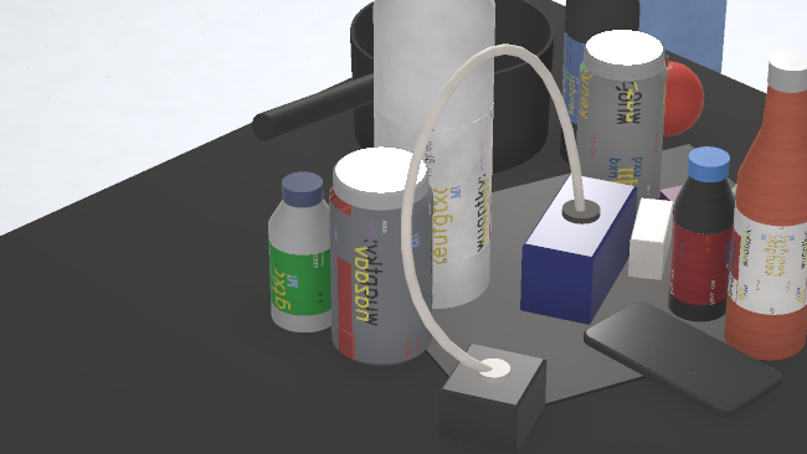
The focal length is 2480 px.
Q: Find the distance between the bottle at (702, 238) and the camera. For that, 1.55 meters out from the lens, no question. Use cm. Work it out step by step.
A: Depth ≈ 155.0 cm, as given
There's nothing to calculate: the depth is 155.0 cm.
